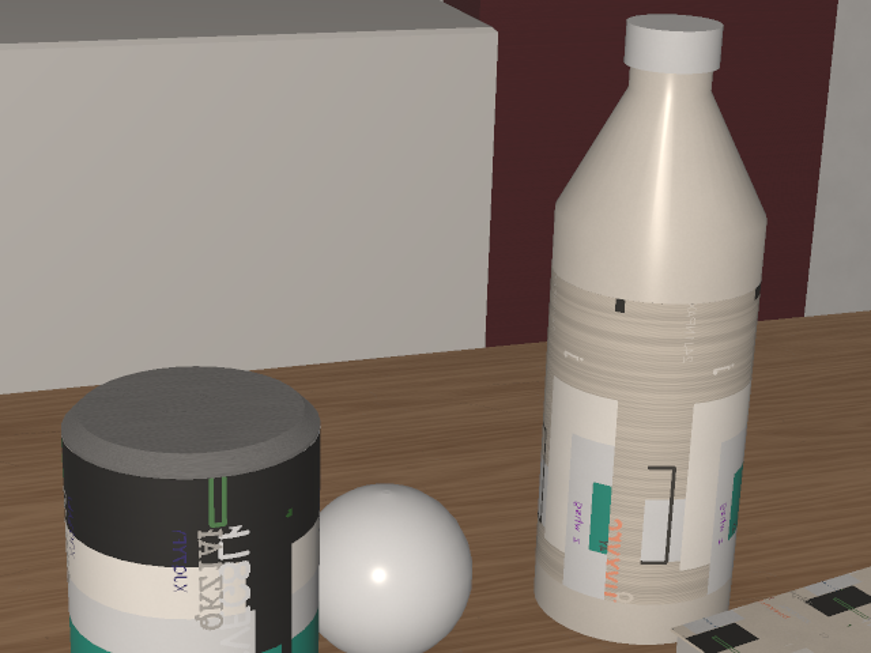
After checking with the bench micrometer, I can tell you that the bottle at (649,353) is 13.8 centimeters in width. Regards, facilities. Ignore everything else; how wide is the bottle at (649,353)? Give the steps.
Physical size = 13.8 cm (your figure)
No estimate is needed, so the answer is 13.8 cm.
